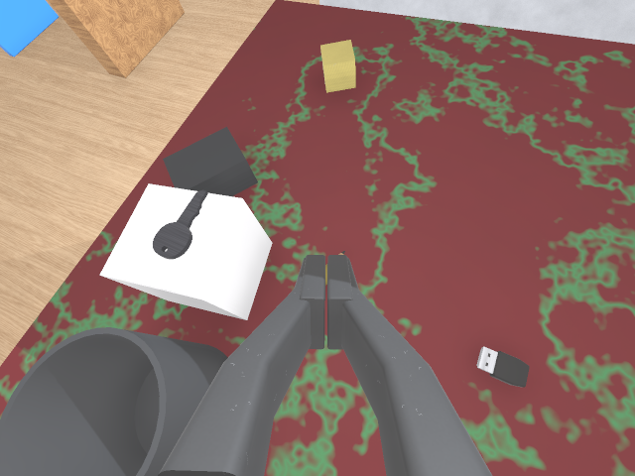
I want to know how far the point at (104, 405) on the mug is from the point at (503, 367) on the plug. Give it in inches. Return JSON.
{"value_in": 9.9}
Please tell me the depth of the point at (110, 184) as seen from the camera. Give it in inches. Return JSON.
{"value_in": 47.3}
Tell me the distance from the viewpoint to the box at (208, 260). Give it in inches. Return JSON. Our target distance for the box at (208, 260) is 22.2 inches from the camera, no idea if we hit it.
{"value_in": 6.8}
